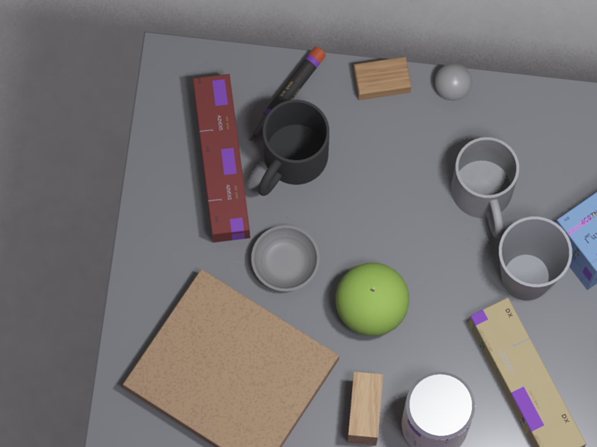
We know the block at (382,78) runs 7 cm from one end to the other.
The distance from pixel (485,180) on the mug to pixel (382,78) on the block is 19 cm.
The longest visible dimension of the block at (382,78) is 7 cm.
